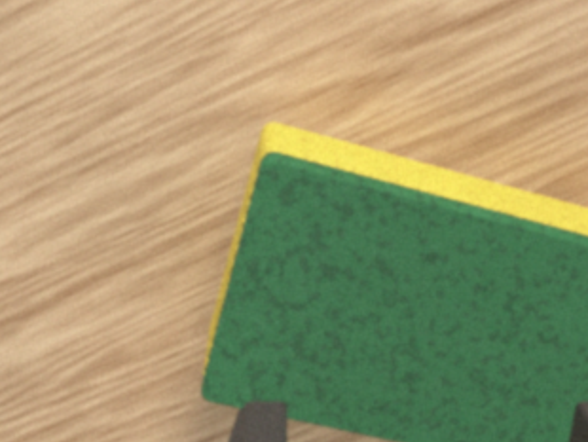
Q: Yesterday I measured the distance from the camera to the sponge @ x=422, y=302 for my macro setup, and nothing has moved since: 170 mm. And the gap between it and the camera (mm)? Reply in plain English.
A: 170 mm.
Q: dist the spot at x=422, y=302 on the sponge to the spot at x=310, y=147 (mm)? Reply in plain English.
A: It comes to 42 mm.
